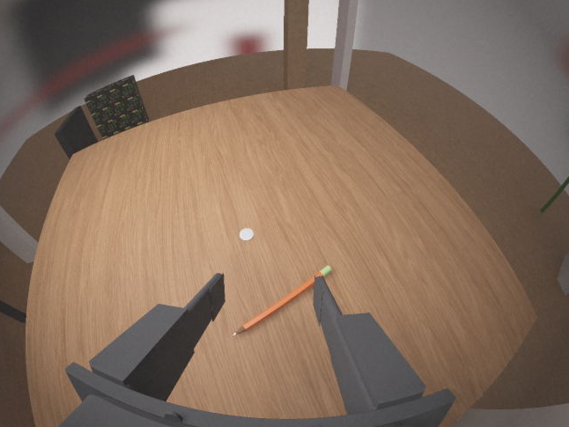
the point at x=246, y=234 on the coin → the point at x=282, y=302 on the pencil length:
4.2 inches.
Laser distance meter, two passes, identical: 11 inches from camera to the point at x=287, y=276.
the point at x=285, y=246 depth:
12 inches.
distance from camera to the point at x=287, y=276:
11 inches.
